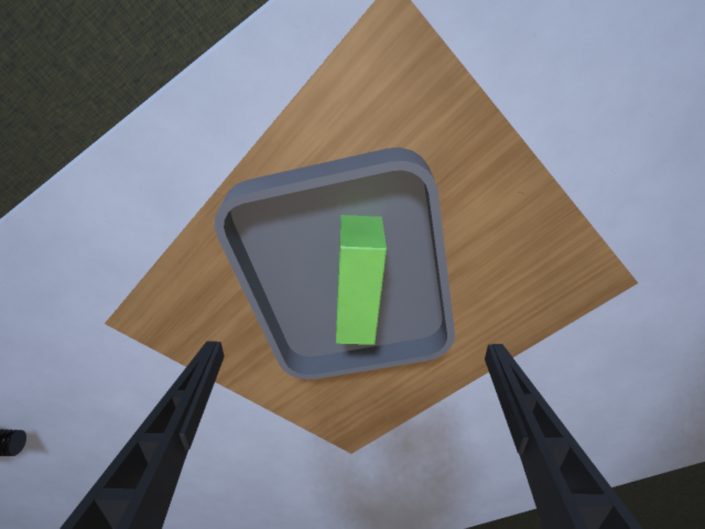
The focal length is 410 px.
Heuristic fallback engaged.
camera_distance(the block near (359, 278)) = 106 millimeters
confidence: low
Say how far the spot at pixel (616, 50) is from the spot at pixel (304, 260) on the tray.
241 millimeters.
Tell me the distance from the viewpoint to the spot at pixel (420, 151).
274 millimeters.
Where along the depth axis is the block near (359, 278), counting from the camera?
274 millimeters.
